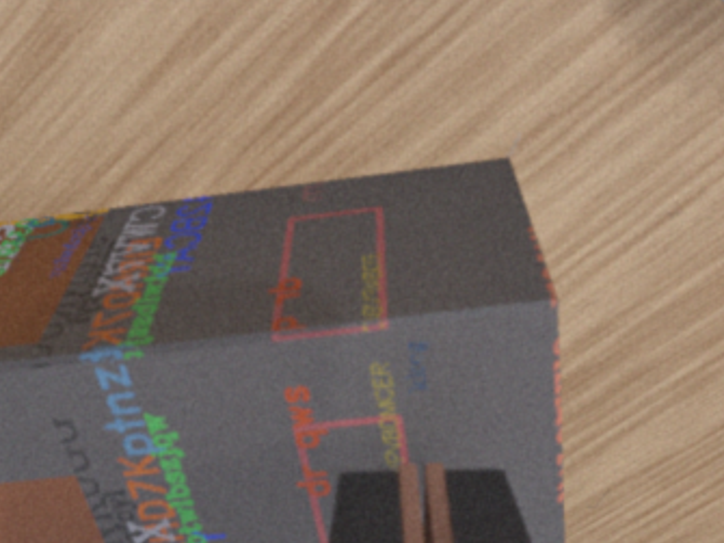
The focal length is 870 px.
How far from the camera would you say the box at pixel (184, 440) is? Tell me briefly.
Approximately 10.6 centimeters.
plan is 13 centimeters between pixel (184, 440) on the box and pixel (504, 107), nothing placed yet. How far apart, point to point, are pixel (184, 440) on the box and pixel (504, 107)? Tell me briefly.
6.3 centimeters or so.
